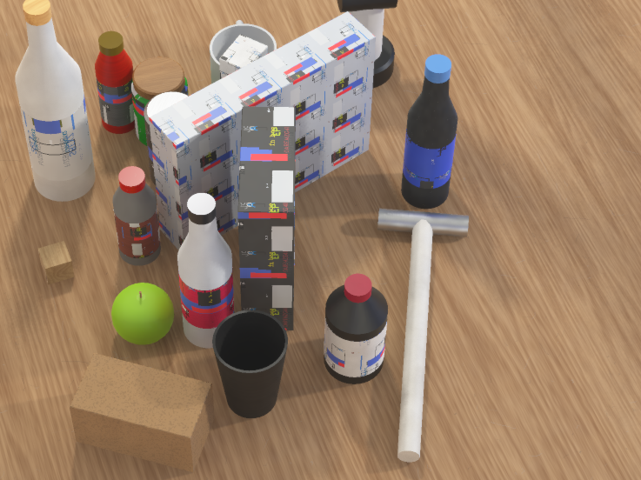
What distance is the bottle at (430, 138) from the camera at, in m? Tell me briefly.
Somewhere near 1.9 meters.
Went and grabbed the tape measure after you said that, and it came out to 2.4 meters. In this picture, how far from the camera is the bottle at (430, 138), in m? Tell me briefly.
I'll go with the given 2.4 meters.
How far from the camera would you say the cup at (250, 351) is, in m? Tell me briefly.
The depth is 2.3 meters.
